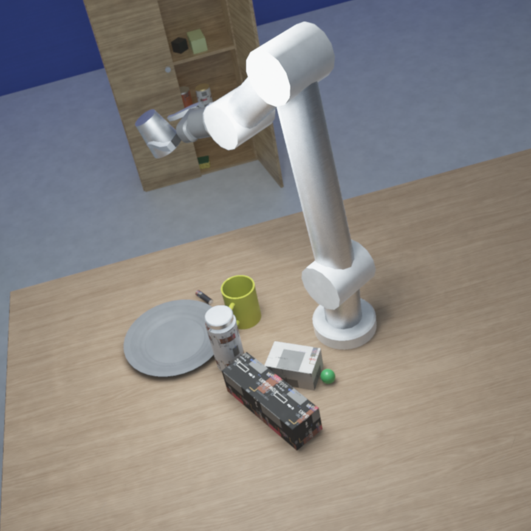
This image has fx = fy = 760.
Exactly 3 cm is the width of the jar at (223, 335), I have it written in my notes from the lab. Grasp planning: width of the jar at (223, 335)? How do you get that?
Physical span = 3.0 cm, as given
No estimate is needed, so the answer is 3.0 cm.
